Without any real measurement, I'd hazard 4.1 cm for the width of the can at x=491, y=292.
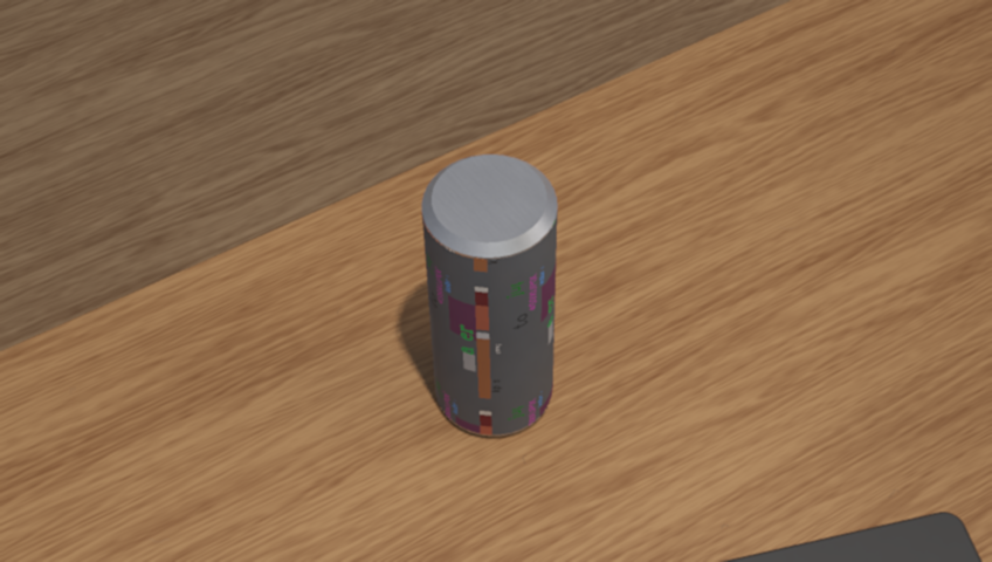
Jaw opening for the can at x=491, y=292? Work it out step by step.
Distance ≈ 66.0 cm
Opposite edges: (428, 295), (555, 295)
Size in pixels = 555 - 428 = 127 px
Focal length ≈ 1630 px
True size = distance · size in pixels / focal length = 66.0 · 127 / 1630 = 5.1 cm
